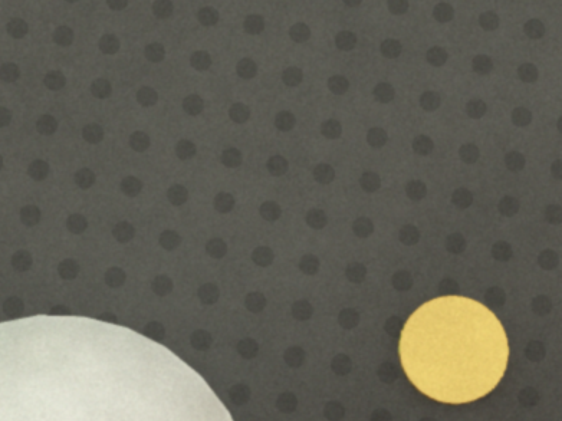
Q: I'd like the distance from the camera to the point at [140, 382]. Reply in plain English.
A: Roughly 404 millimeters from the viewpoint.
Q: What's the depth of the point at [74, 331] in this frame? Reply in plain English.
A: Roughly 412 millimeters.
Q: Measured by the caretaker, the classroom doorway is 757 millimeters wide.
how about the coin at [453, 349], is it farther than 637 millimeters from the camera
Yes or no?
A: No
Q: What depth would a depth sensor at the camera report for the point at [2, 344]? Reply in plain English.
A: Approximately 408 millimeters.
